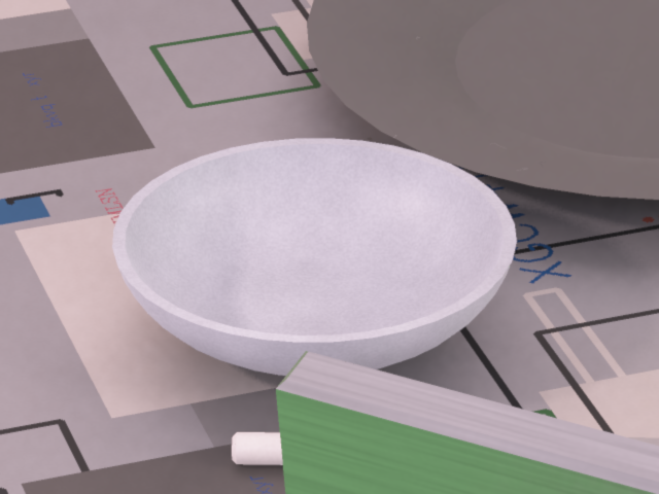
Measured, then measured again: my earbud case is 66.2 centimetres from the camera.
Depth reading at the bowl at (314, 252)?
91.7 centimetres
